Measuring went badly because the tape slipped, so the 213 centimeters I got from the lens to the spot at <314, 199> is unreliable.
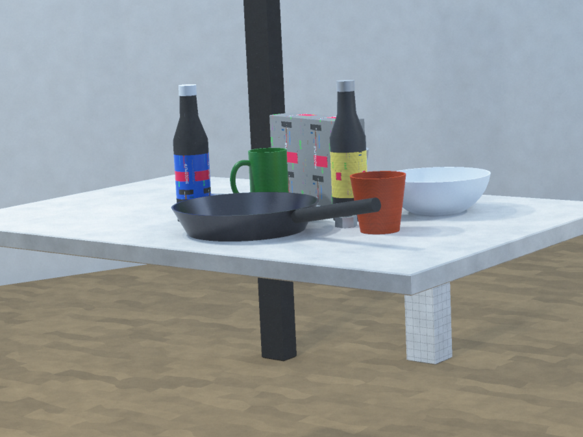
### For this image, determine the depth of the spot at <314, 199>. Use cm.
241 centimeters

